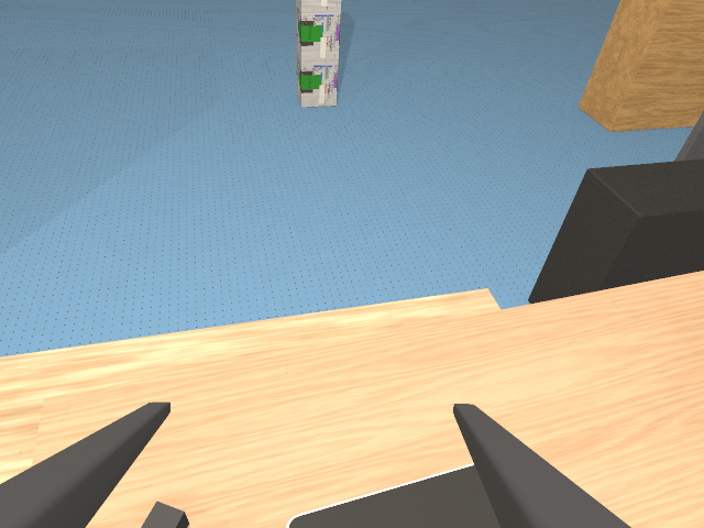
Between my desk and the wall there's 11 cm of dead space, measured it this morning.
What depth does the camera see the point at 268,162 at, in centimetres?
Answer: 202
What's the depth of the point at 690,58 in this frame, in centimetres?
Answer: 226
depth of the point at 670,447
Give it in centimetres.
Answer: 36
